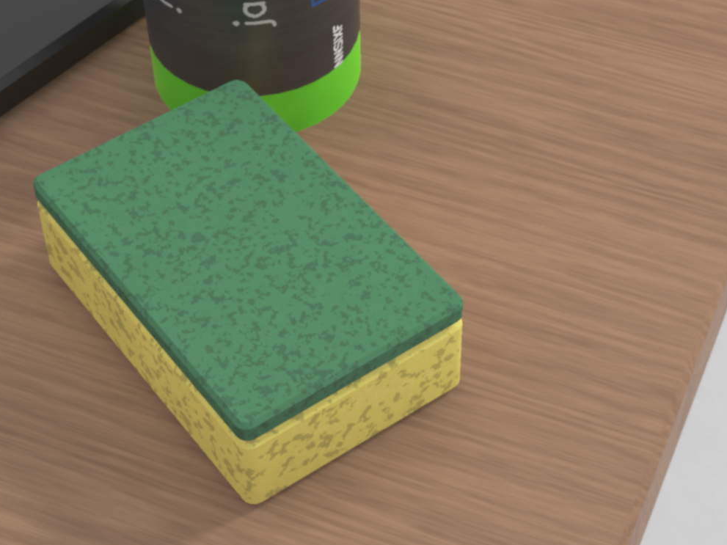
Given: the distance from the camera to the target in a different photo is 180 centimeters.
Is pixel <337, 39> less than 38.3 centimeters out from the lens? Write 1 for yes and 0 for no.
0
